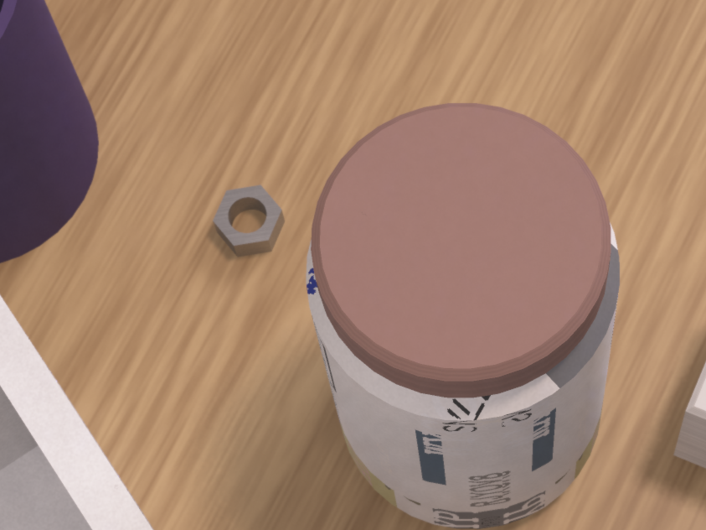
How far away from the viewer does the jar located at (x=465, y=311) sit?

41 cm

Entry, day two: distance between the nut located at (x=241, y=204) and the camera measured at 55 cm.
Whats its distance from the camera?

55 cm

